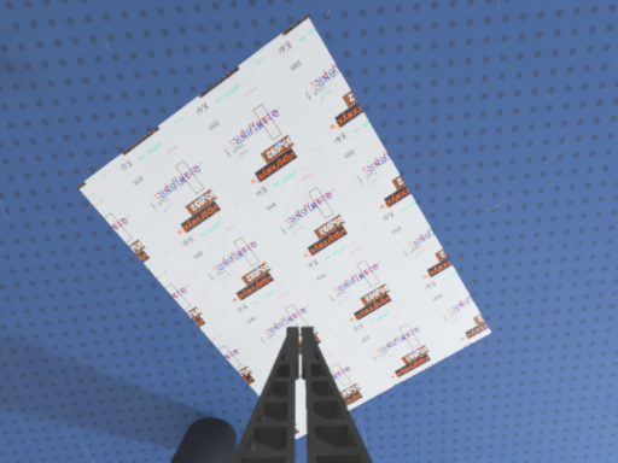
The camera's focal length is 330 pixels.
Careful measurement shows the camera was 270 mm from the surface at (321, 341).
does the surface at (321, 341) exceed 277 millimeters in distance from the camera No
